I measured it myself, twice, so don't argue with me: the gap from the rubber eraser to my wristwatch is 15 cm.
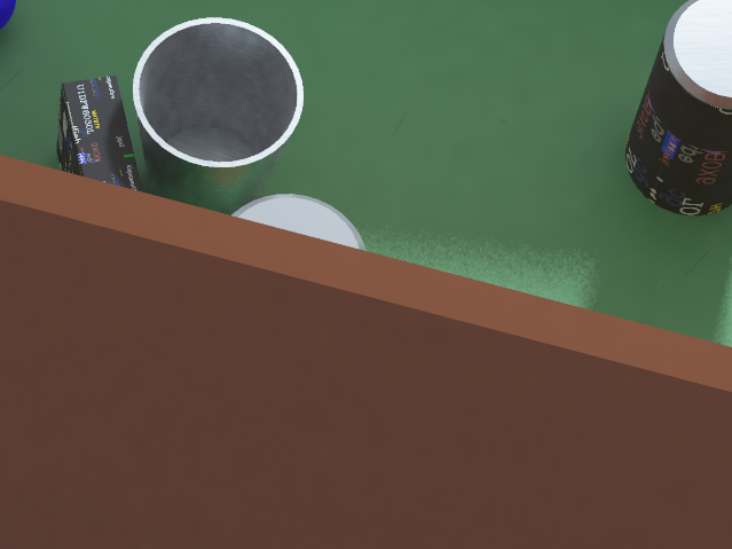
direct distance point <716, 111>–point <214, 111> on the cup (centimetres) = 26
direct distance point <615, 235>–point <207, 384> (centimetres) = 35
